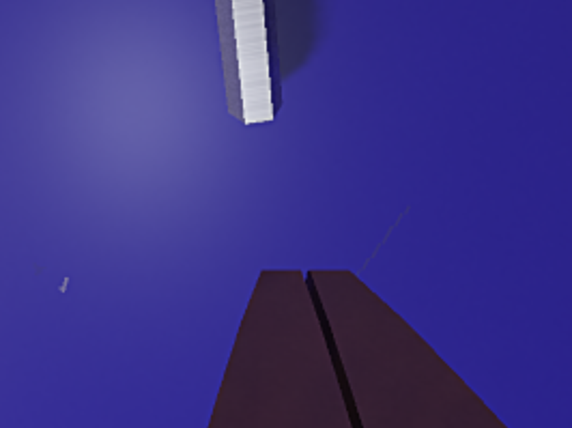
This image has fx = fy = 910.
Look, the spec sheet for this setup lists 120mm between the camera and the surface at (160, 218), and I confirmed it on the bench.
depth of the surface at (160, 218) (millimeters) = 120
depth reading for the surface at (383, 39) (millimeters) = 108
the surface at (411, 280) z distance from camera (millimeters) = 135
